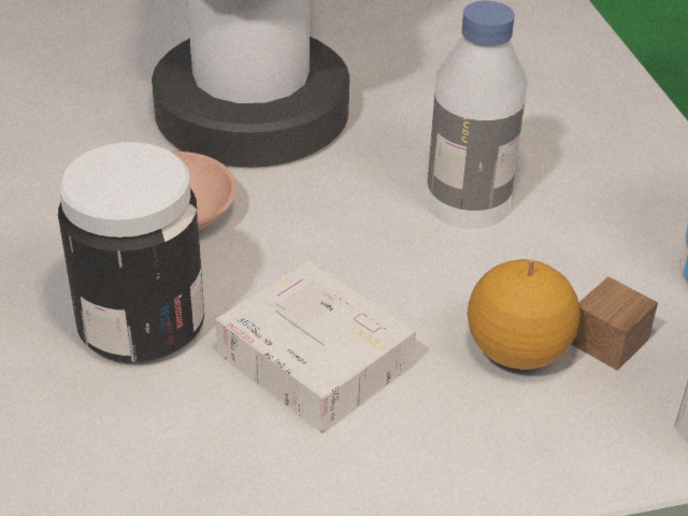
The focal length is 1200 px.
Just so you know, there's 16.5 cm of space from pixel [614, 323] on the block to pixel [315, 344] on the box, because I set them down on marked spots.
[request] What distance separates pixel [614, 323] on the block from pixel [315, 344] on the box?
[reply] 16.5 cm
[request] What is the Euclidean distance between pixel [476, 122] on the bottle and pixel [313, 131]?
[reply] 13.7 cm
